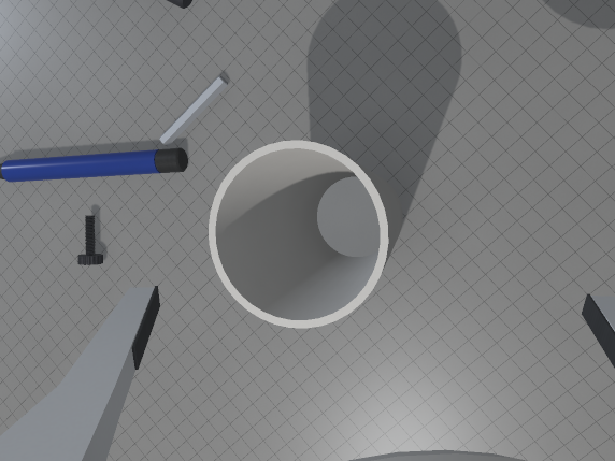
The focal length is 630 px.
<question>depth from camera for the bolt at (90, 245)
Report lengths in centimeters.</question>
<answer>37.6cm.</answer>
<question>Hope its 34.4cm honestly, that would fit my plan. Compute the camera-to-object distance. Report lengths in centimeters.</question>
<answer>37.6cm.</answer>
